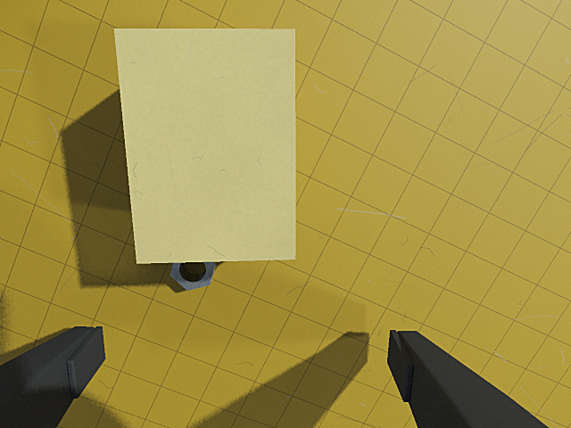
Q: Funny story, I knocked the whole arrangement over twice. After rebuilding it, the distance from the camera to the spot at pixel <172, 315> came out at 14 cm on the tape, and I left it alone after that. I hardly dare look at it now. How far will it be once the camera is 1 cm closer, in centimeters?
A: That would be 13 cm.
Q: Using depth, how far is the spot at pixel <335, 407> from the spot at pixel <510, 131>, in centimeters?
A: I get 11.3 cm.
